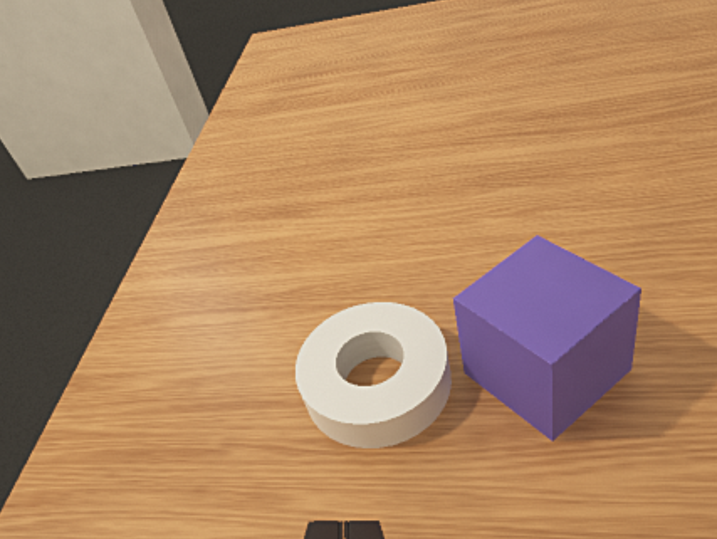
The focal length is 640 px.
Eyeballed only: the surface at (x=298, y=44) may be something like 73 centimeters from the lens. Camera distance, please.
63 centimeters
